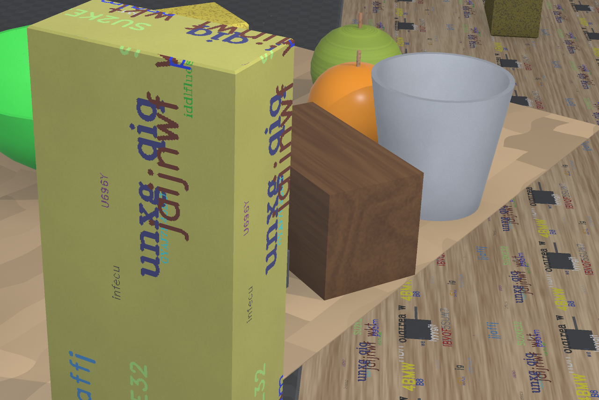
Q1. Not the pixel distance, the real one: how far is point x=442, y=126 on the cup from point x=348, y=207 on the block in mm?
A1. 93

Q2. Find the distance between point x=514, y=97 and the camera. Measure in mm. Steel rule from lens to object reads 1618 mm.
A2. 1618

